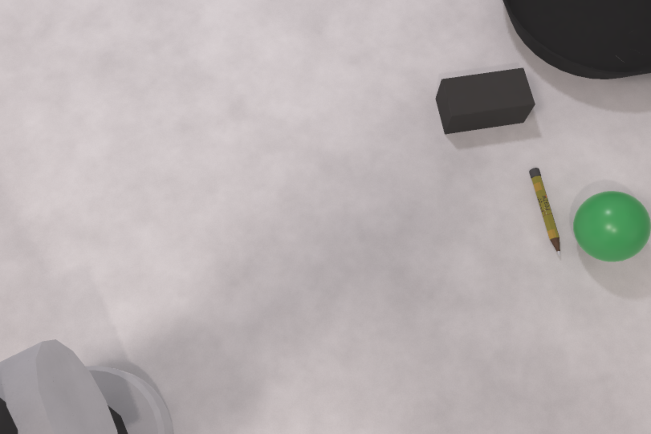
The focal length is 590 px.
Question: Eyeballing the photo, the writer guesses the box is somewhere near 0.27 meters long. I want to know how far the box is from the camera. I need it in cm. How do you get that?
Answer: Actual span ≈ 9.4 cm
Endpoints: (437, 107), (531, 93)
Span in the image = √((531 − 437)² + (107 − 93)²) = 95 px
Depth = focal length × actual span / span in the image = 590 × 9.4 / 95 = 58.4 cm
